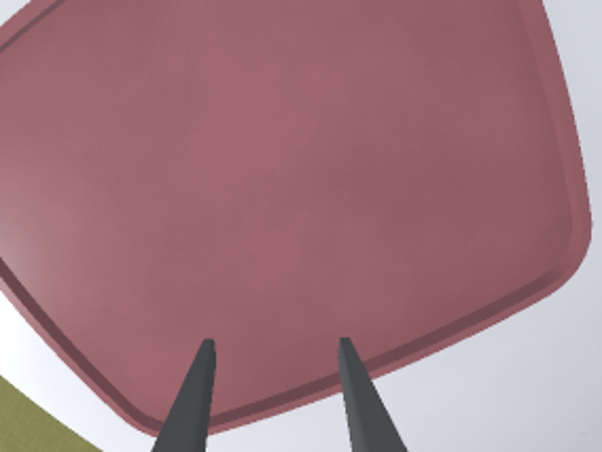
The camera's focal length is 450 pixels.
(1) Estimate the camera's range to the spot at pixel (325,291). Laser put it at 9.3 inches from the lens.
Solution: That's 9.3 inches.
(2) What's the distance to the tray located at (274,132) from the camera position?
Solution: The depth is 7.7 inches.
